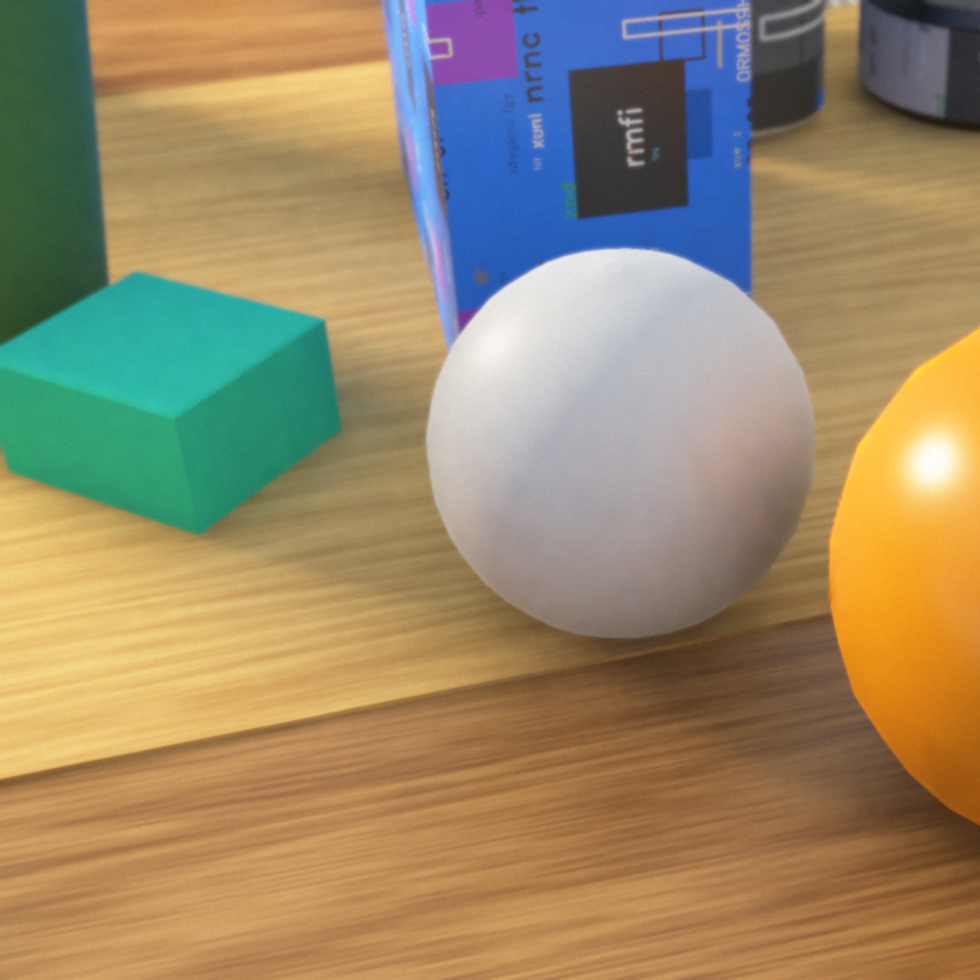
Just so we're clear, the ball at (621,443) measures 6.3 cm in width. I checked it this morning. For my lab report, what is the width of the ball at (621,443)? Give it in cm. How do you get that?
Physical span ≈ 6.3 cm (given)
No estimate is needed, so the answer is 6.3 cm.
